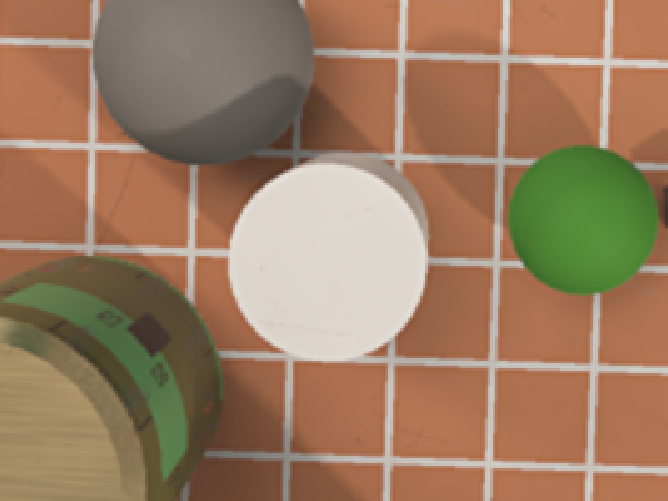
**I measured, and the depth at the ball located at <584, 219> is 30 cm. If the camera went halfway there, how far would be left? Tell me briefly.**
That would be 15 cm.

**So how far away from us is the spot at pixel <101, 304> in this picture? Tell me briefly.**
The camera sees the spot at pixel <101, 304> at a depth of 28.9 cm.

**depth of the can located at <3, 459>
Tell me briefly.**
The depth of the can located at <3, 459> is 25.2 cm.

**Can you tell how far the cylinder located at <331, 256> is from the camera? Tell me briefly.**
The camera is separated from the cylinder located at <331, 256> by 28.2 cm.

